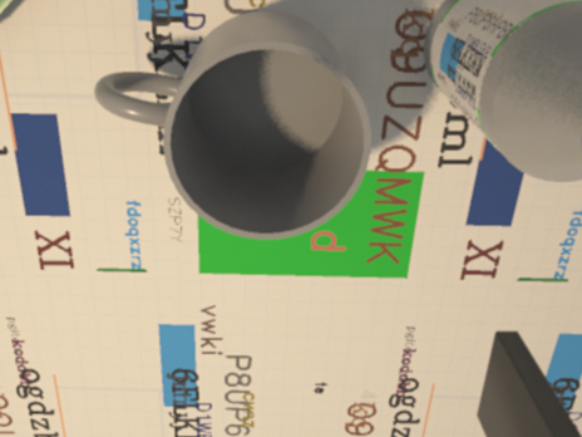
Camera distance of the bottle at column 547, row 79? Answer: 210 millimetres.
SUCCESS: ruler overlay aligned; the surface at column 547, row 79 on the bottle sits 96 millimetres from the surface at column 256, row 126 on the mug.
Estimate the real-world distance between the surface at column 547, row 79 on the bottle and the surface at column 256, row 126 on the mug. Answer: 96 millimetres.
